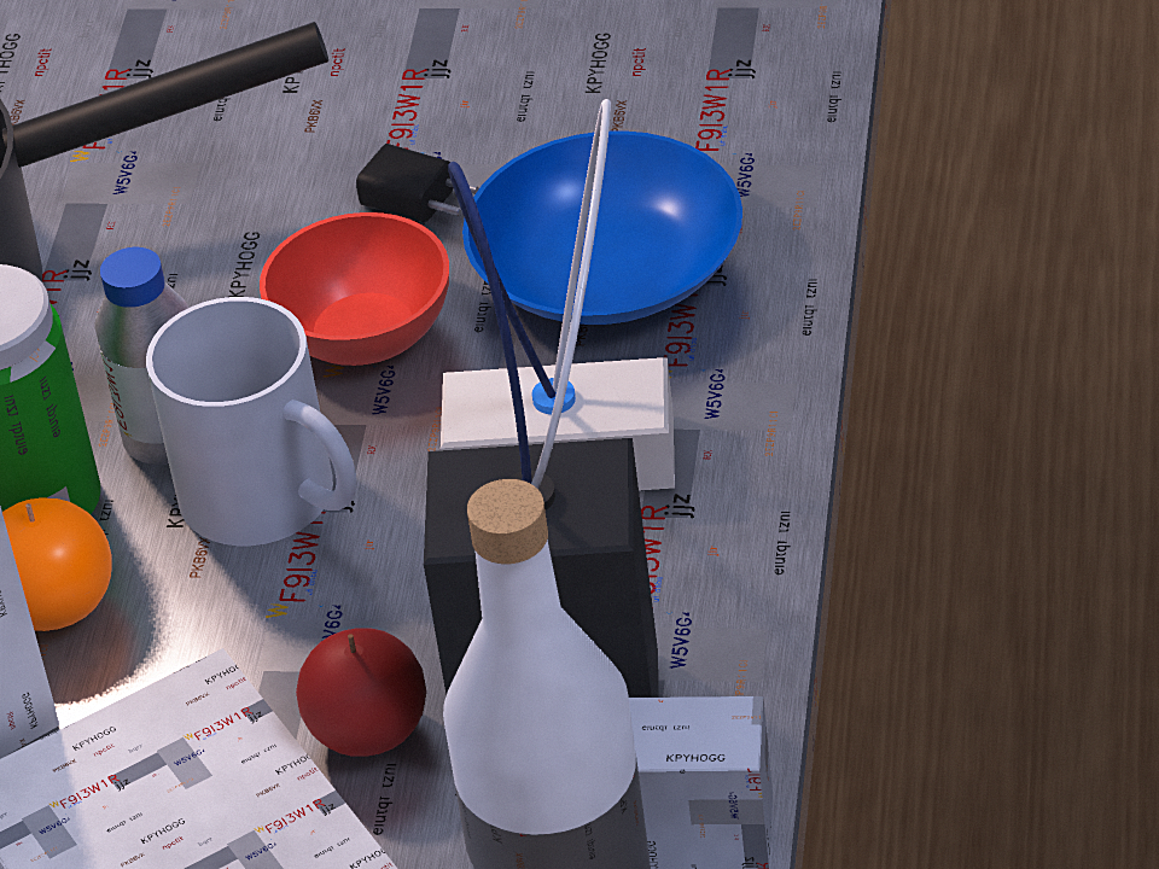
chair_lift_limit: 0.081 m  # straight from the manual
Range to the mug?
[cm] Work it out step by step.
Physical size ≈ 12.2 cm
Endpoints: (198, 304), (285, 536)
Size in pixels = √((285 - 198)² + (536 - 304)²) = 248 px
Focal length ≈ 4090 px
Depth = focal length · physical size / size in pixels = 4090 · 12.2 / 248 = 201.2 cm
